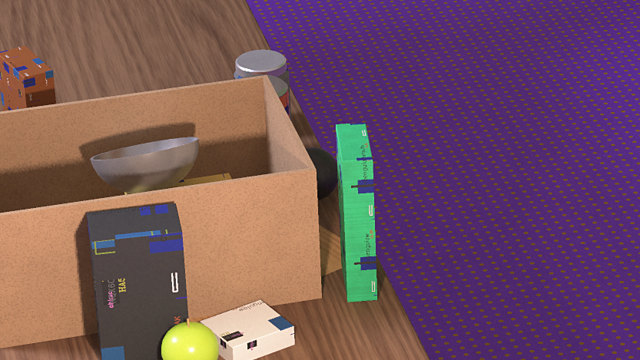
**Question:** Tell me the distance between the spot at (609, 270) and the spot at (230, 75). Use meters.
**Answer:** 1.15 meters

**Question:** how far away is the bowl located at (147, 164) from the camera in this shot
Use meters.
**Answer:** 3.06 meters

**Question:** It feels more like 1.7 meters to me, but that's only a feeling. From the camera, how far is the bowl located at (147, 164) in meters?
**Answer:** 3.06 meters

